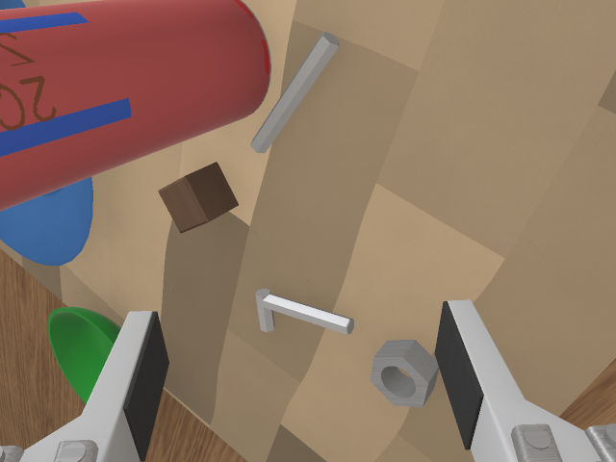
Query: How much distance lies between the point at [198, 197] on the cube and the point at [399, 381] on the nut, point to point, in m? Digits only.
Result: 0.125
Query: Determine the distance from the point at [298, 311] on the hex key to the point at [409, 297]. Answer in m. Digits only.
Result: 0.059
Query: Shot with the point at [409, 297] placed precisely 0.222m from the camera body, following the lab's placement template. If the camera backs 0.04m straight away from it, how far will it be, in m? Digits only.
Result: 0.262
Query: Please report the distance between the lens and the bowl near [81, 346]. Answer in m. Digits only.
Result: 0.412
